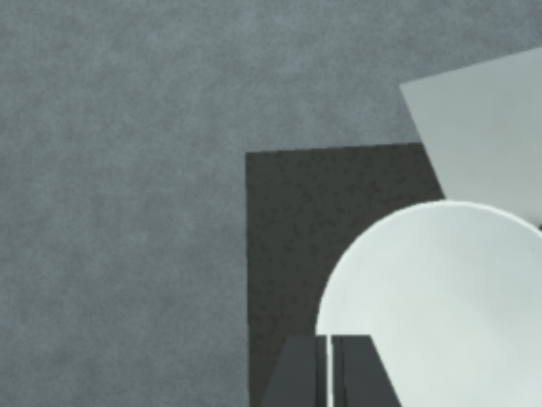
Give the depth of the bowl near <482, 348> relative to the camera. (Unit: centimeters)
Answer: 36.8 centimeters.
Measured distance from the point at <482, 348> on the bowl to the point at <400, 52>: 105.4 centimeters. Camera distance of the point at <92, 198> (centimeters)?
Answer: 121.7 centimeters.
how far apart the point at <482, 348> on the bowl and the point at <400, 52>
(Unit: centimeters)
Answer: 105.4 centimeters.
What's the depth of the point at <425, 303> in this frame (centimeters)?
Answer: 38.2 centimeters.
